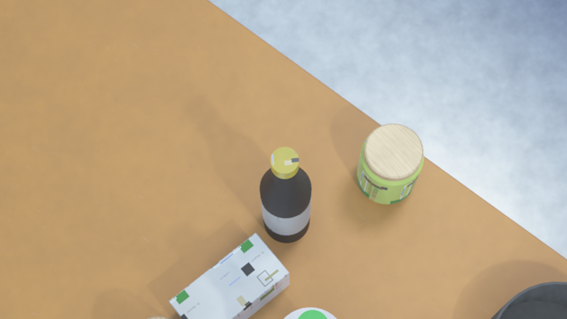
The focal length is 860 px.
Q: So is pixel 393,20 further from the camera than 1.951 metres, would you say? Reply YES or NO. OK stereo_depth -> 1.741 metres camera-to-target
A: NO
